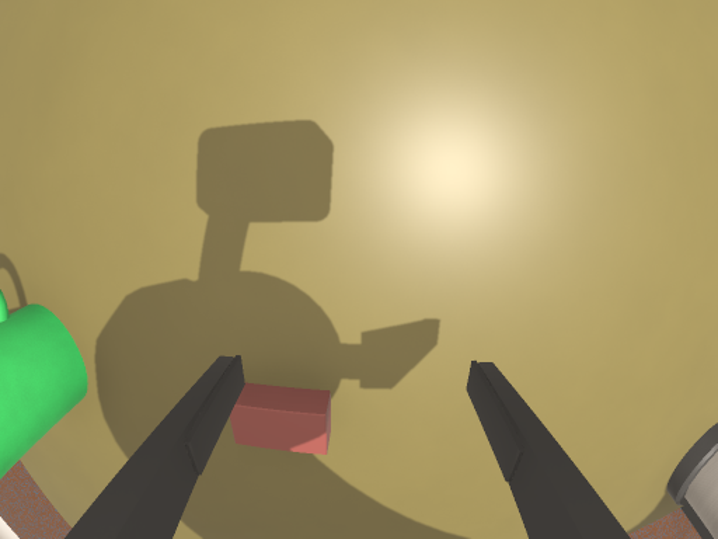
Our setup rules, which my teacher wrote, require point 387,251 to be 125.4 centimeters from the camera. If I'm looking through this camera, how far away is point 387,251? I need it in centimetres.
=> 13.6 centimeters
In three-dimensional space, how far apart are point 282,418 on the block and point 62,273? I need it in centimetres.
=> 14.6 centimeters
